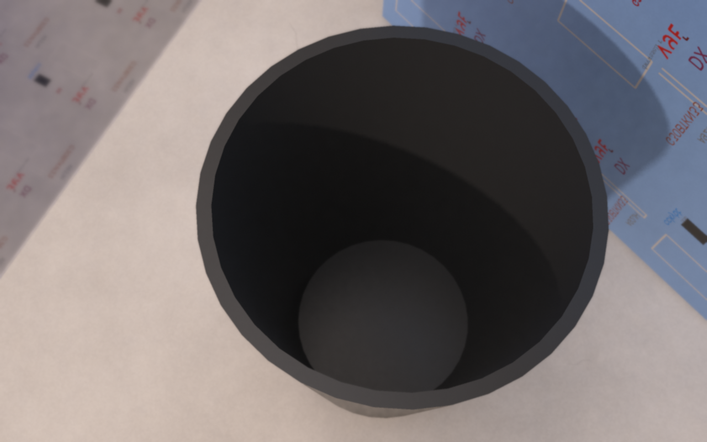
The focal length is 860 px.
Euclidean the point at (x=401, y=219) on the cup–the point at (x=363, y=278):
0.02 m
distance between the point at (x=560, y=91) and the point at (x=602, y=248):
0.09 m
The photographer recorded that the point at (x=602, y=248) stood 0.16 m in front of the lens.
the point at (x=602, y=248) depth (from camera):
0.16 m
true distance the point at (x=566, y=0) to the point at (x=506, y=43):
0.03 m
